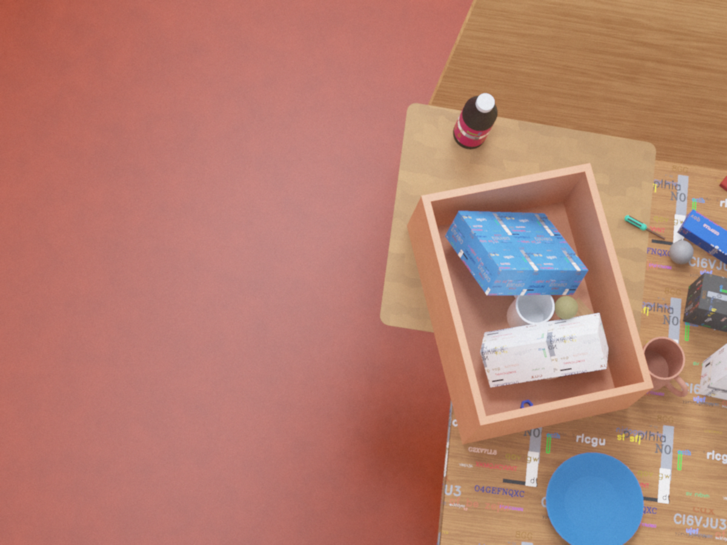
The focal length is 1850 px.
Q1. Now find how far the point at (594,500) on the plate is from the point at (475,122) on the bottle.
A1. 0.68 m.

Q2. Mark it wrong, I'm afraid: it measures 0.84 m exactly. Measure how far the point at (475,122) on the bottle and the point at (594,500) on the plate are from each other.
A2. 0.84 m.

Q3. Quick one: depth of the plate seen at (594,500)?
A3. 3.9 m.

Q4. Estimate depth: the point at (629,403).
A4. 3.91 m.

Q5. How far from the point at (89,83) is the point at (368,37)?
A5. 0.8 m.

